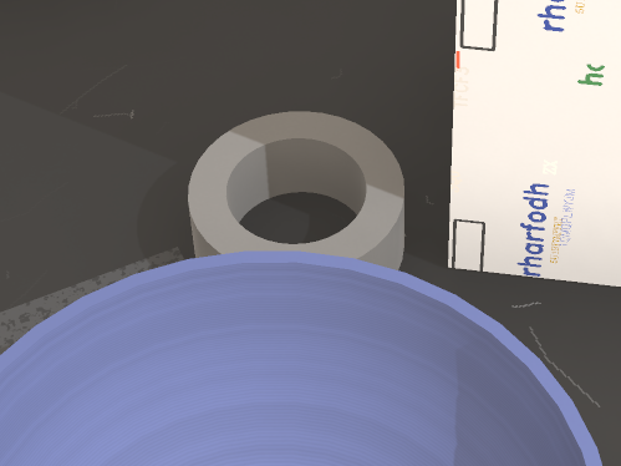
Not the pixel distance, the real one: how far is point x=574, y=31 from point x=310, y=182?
9.8 centimeters
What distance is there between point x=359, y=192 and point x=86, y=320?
8.9 centimeters
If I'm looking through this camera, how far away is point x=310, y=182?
44.5 centimeters
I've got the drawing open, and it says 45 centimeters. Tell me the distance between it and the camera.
45 centimeters
